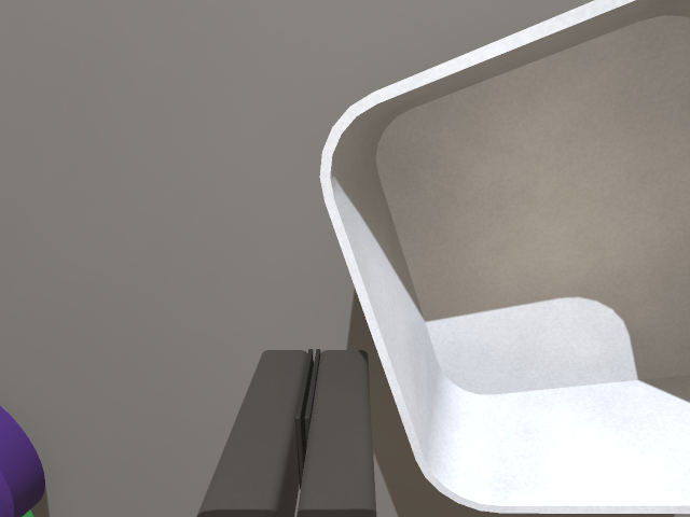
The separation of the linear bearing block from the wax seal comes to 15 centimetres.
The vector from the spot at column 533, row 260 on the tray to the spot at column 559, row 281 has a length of 0.9 centimetres.
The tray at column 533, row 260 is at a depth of 10.9 centimetres.
